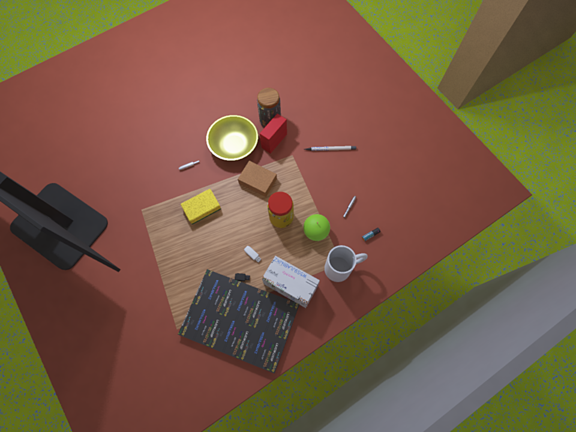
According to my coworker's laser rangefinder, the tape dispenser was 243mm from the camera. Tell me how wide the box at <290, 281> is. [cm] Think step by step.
Depth ≈ 96.7 cm
Edge pixels: (283, 294), (297, 268)
Apparent span = √((297 - 283)² + (294 - 268)²) = 30 px
Focal length ≈ 410 px
True span = depth × apparent span / focal length = 96.7 × 30 / 410 = 7.1 cm
